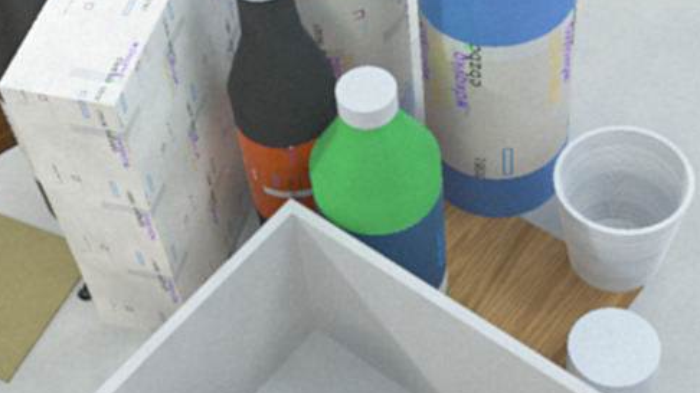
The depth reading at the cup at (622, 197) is 79.8 centimeters.
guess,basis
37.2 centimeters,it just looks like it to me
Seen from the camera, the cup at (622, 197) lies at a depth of 79.8 centimeters.
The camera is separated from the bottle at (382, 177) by 66.9 centimeters.
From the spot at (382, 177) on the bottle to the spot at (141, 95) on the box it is 12.7 centimeters.
